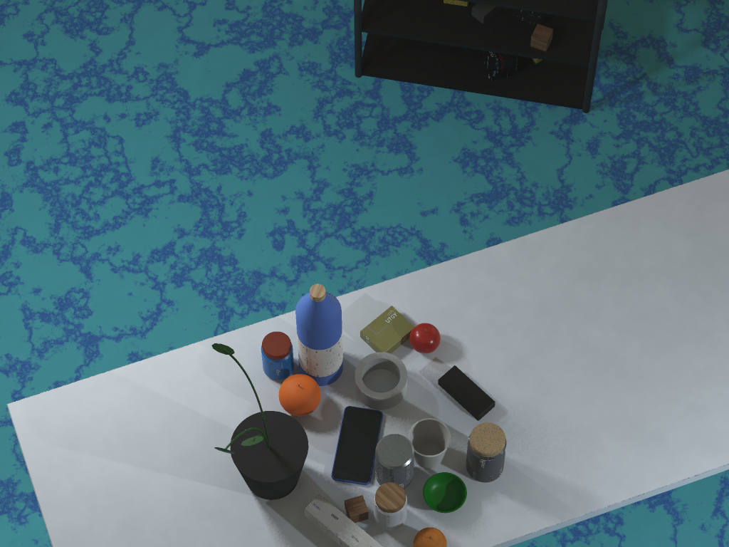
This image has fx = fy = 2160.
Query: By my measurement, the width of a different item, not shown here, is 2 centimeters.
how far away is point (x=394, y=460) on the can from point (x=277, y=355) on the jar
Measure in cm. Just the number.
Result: 32
